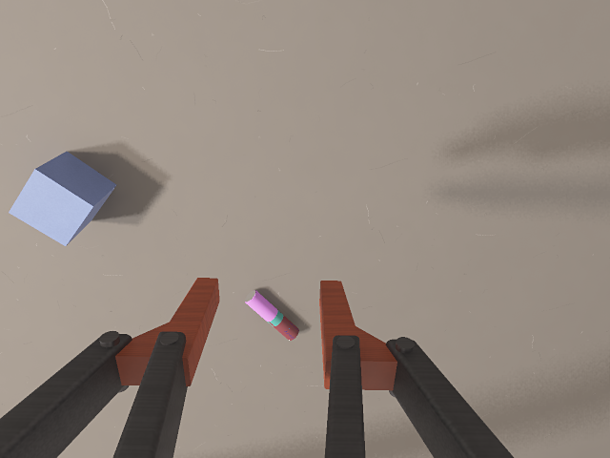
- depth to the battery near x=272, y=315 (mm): 259
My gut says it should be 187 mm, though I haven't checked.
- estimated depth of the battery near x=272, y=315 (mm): 259
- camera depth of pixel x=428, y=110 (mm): 211
